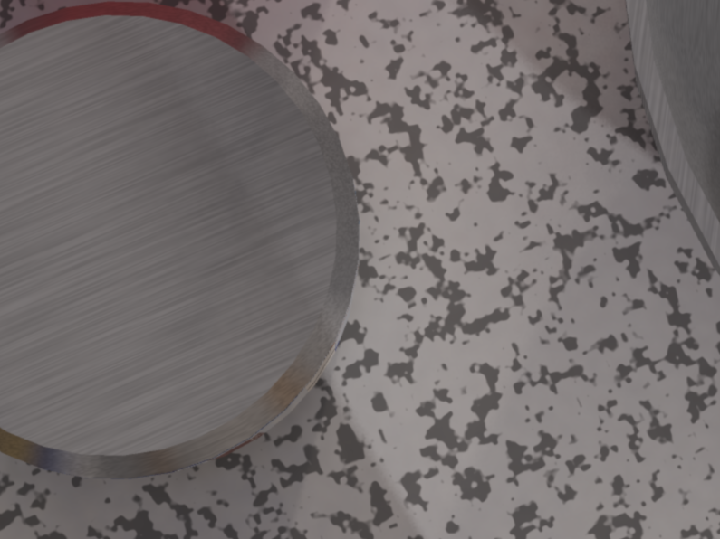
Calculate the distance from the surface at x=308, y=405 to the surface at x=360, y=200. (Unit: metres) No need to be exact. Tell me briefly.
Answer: Just about 0.04 metres.
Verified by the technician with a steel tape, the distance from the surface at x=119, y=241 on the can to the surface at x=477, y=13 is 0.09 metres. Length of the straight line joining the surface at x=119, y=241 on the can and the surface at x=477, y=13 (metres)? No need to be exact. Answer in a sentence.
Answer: It comes to 0.09 metres.
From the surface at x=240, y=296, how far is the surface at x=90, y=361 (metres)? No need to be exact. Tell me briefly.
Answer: 0.03 metres
